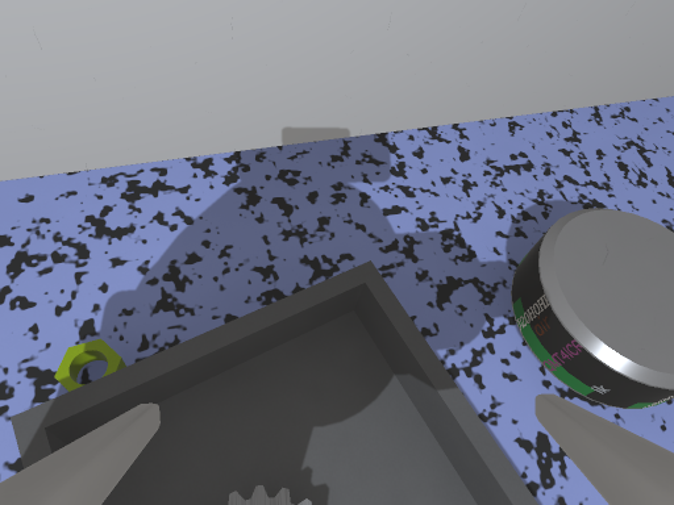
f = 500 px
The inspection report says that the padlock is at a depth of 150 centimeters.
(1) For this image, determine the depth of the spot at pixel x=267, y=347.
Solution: 19.5 centimeters
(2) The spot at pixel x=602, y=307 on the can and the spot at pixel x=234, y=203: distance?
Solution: 16.5 centimeters
